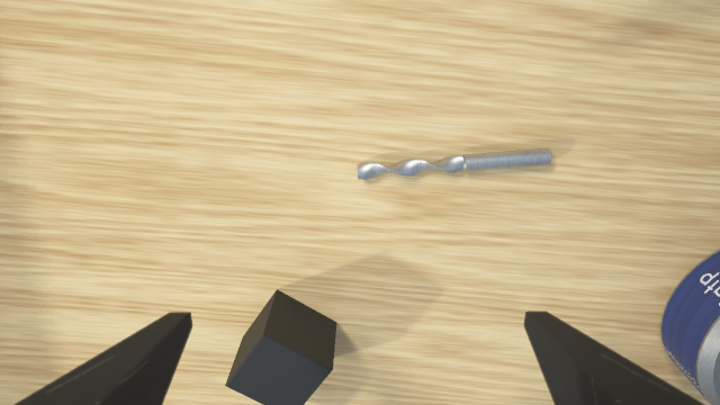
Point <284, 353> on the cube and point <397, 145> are 10cm apart.
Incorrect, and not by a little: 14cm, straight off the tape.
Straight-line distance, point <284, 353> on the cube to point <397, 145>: 14cm.
